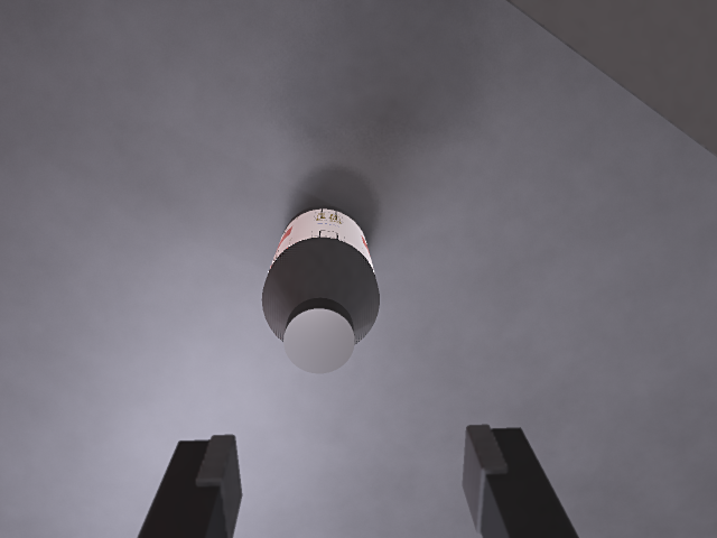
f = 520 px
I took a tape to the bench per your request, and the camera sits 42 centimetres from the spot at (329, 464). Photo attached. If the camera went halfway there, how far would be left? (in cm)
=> 21 cm
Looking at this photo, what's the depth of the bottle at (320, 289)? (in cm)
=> About 23.3 cm
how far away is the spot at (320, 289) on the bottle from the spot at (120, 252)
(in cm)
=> About 19.6 cm
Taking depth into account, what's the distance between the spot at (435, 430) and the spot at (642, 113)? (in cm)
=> About 27.5 cm
